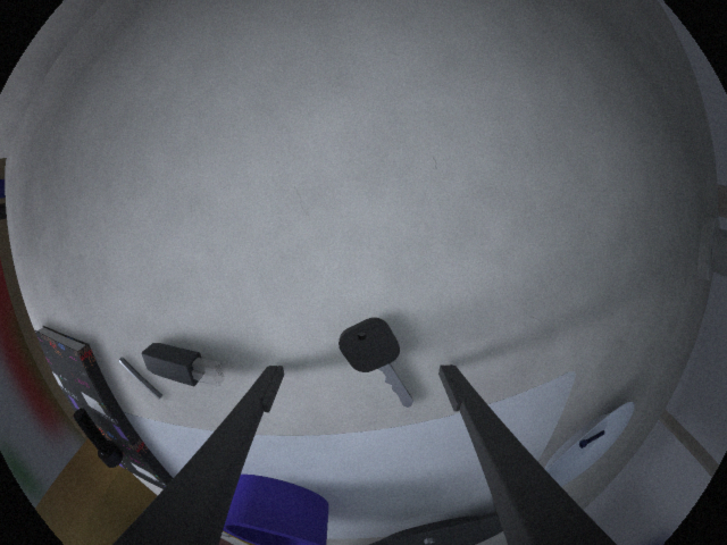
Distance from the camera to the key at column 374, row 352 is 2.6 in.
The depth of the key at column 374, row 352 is 2.6 in.
